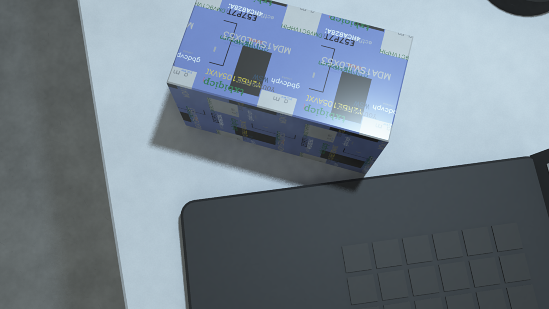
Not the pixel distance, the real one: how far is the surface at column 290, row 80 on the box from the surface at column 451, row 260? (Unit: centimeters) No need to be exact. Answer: The 3D distance between the surface at column 290, row 80 on the box and the surface at column 451, row 260 comes to 15cm.
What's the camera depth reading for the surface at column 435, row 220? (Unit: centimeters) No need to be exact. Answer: The camera sees the surface at column 435, row 220 at a depth of 35cm.
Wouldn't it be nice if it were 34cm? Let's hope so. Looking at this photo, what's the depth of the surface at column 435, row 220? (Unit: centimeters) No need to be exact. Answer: The depth of the surface at column 435, row 220 is 35cm.
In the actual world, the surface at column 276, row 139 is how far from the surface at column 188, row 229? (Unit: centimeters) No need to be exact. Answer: Going straight from the surface at column 276, row 139 to the surface at column 188, row 229 covers 8cm.
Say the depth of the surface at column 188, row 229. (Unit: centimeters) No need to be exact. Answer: The distance between the lens and the surface at column 188, row 229 is 34cm.
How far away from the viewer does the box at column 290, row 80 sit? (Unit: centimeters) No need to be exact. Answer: Relative to the camera, the box at column 290, row 80 sits at a depth of 30cm.
